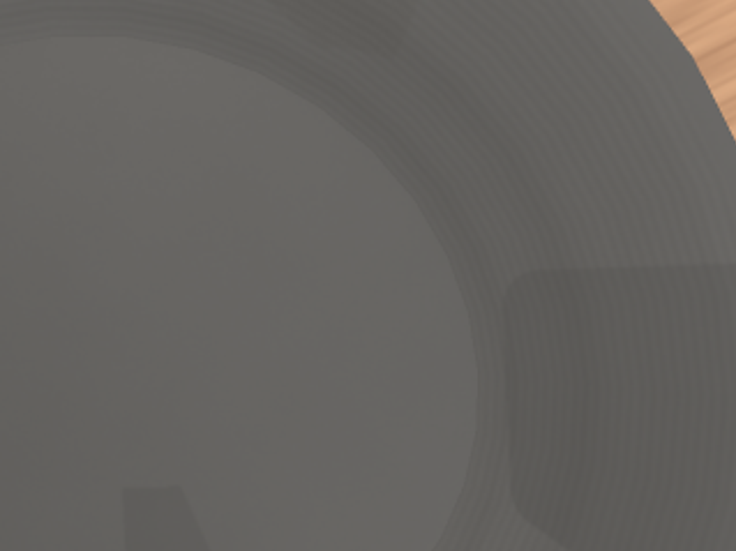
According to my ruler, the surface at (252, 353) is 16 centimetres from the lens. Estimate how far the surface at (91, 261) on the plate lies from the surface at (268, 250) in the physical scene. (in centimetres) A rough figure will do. 2
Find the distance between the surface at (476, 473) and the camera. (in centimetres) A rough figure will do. 16
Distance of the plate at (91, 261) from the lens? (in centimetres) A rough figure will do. 16
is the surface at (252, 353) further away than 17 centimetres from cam no
